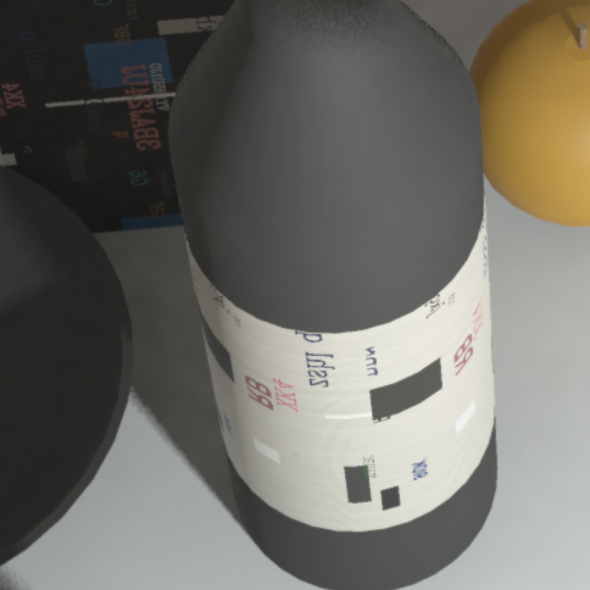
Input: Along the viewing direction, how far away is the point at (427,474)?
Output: 38.5 inches
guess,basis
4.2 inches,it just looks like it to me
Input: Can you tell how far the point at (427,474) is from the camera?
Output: 38.5 inches
